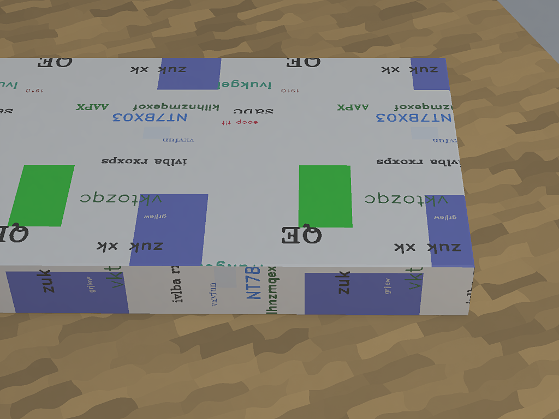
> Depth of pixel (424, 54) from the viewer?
Pixel (424, 54) sits about 690 millimetres away.
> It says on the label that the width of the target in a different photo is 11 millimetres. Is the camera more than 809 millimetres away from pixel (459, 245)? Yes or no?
no
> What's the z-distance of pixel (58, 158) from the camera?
About 575 millimetres.
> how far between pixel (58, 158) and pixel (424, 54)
Just about 234 millimetres.
